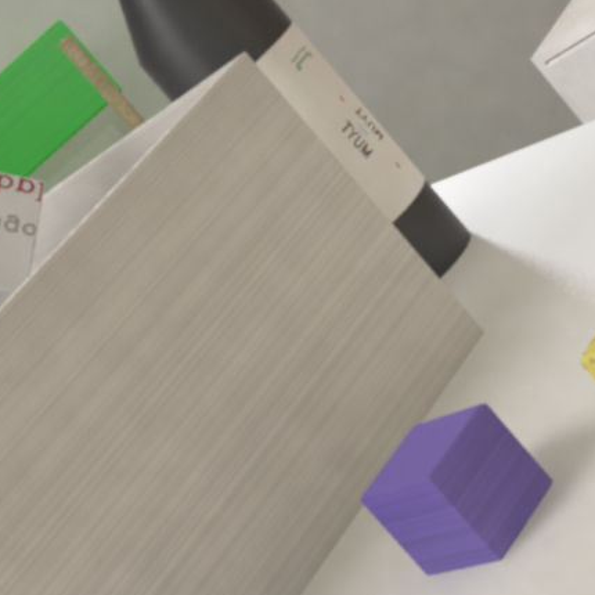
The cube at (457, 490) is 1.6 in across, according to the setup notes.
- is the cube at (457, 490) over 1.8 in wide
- no
